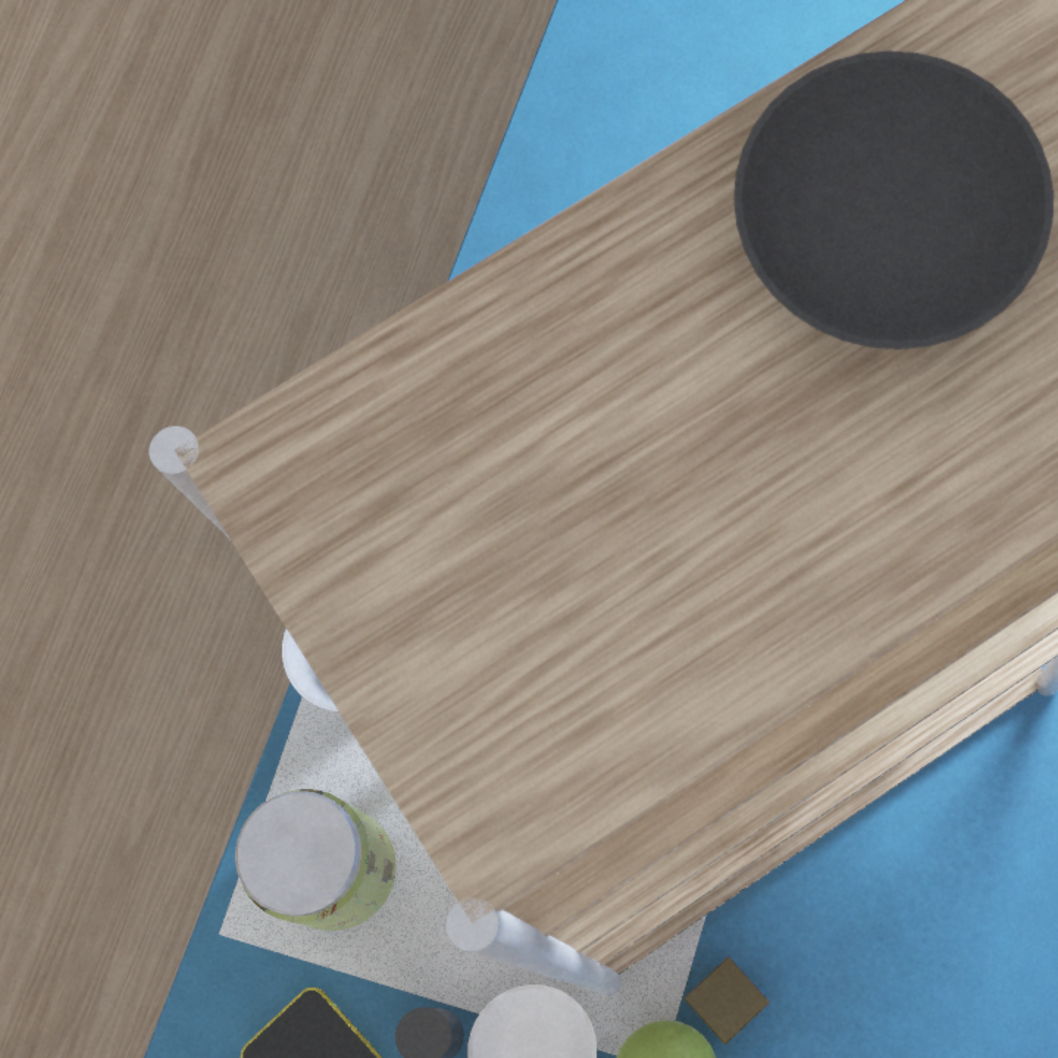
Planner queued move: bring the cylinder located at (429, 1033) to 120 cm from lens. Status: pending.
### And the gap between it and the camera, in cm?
About 135 cm from the camera.

